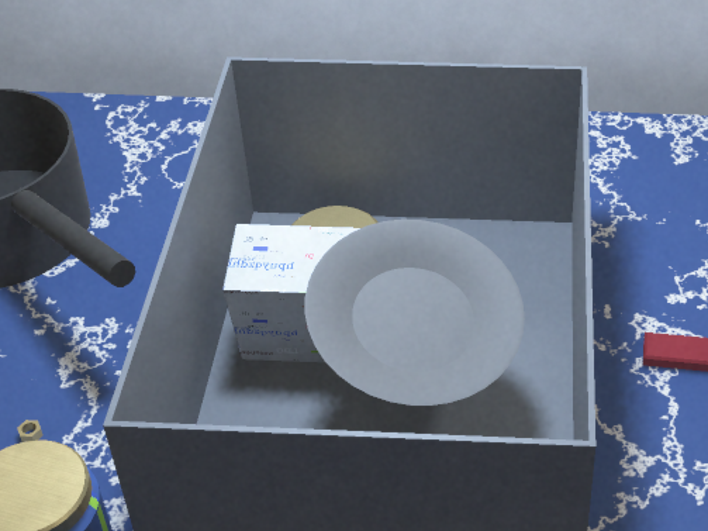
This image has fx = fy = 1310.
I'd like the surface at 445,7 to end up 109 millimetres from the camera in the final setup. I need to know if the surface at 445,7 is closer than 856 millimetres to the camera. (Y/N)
N
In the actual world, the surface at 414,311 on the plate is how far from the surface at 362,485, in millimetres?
177
